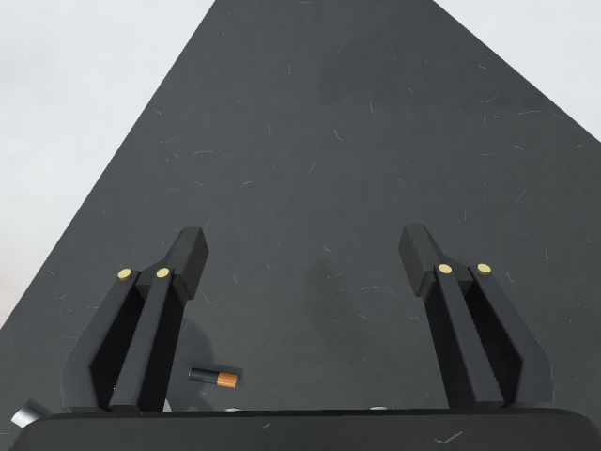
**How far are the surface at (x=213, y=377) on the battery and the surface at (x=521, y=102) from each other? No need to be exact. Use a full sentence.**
Going straight from the surface at (x=213, y=377) on the battery to the surface at (x=521, y=102) covers 14 inches.

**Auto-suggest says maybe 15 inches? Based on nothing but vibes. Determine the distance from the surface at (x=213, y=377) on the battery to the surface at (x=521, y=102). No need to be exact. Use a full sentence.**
The vector from the surface at (x=213, y=377) on the battery to the surface at (x=521, y=102) has a length of 14 inches.

